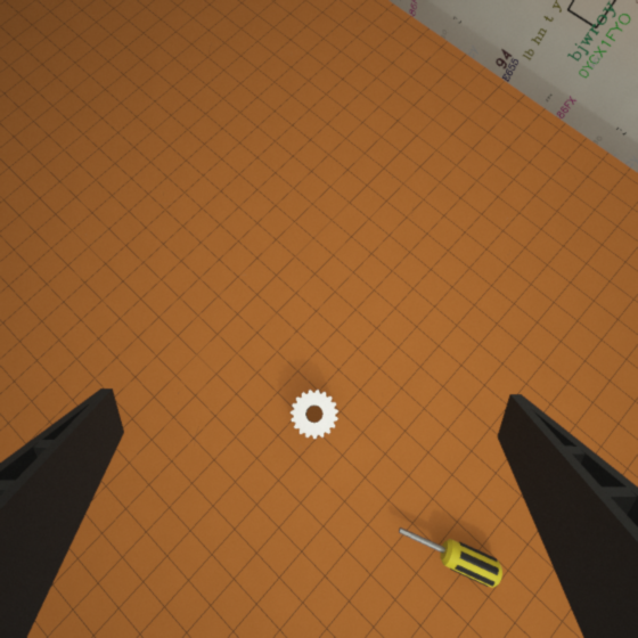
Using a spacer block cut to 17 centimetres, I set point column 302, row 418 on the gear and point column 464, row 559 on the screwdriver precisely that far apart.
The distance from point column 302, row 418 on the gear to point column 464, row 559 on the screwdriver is 17 centimetres.
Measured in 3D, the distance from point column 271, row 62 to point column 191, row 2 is 13.2 centimetres.
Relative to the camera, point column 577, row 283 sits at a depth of 40 centimetres.
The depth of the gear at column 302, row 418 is 35.5 centimetres.
